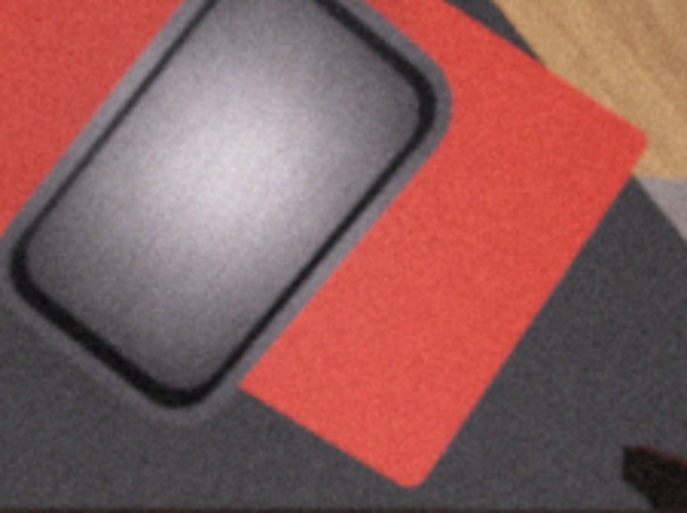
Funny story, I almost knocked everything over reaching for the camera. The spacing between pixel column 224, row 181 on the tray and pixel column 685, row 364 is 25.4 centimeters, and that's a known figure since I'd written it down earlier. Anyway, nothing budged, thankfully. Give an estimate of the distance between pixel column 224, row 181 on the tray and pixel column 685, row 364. 25.4 centimeters
